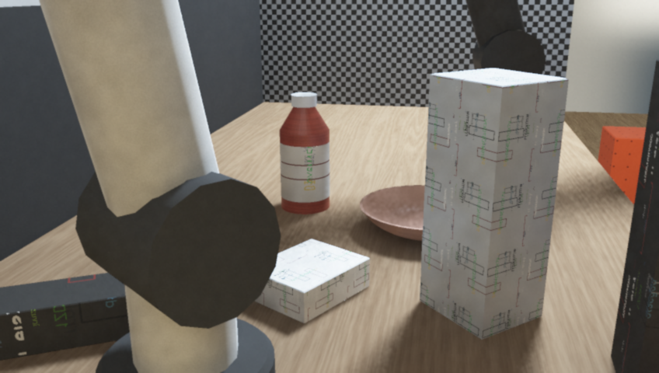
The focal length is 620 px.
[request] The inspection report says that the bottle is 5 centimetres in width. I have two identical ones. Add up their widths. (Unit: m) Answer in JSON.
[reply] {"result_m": 0.1}
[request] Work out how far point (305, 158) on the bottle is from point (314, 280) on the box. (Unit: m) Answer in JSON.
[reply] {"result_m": 0.207}
